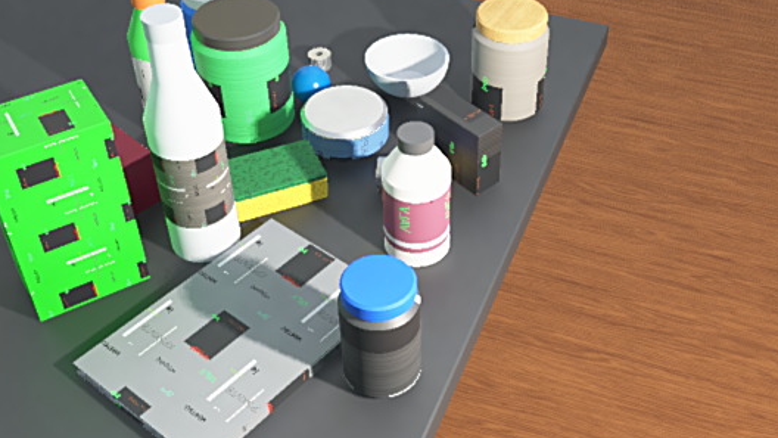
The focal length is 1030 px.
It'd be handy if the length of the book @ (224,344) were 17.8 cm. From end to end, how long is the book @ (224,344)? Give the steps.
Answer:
Depth ≈ 82.1 cm
Endpoints: (135, 420), (325, 252)
Apparent size = √((325 - 135)² + (420 - 252)²) = 254 px
Actual size = depth · apparent size / focal length = 82.1 · 254 / 1030 = 20.2 cm
